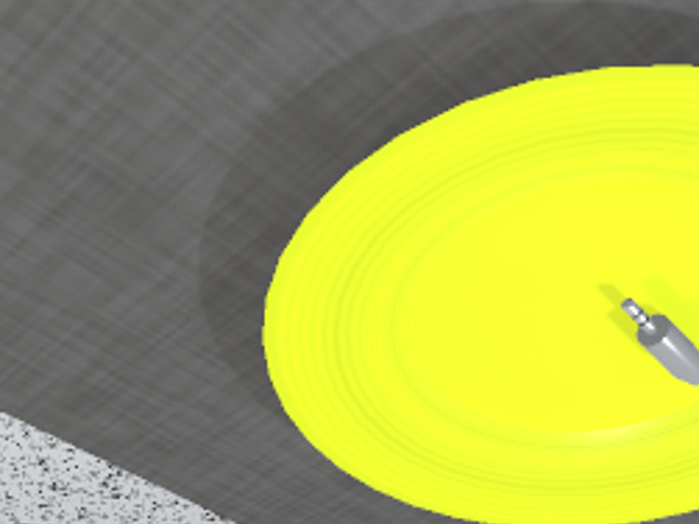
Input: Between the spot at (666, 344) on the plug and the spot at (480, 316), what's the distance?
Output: Roughly 2 in.
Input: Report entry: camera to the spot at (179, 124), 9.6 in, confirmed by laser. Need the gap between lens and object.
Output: 9.6 in.
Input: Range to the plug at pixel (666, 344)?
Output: The depth is 10.7 in.
